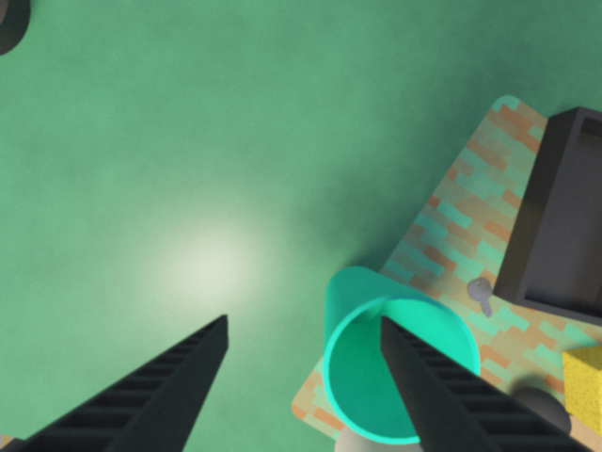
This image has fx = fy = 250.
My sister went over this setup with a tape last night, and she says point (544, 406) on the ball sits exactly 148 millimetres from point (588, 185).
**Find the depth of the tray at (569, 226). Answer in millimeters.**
174 millimetres.

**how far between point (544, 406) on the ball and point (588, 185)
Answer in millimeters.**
148 millimetres.

